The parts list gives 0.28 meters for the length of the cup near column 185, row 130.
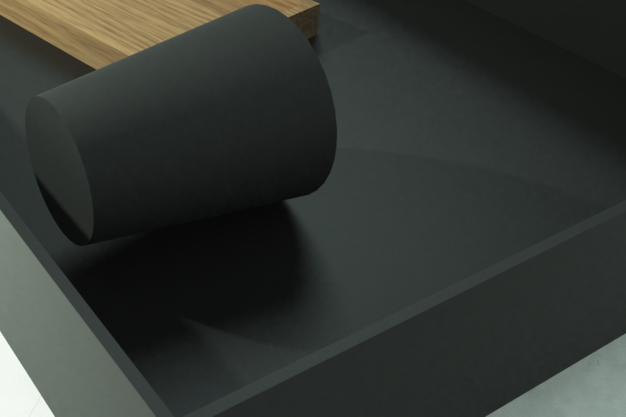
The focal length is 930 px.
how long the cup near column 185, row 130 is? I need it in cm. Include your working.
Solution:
Actual size = 28.0 cm (as stated)
There's nothing to calculate: the length is 28.0 cm.
